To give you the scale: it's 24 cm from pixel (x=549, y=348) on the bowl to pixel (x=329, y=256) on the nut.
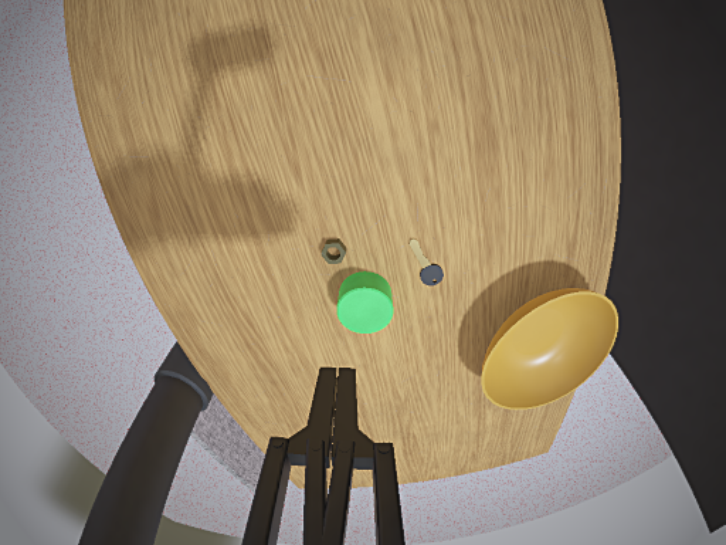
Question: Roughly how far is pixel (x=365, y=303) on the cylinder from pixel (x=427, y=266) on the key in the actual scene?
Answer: 5.6 cm.

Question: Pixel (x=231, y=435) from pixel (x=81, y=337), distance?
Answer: 88 cm.

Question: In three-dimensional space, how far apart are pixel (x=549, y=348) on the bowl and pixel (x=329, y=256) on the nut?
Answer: 24 cm.

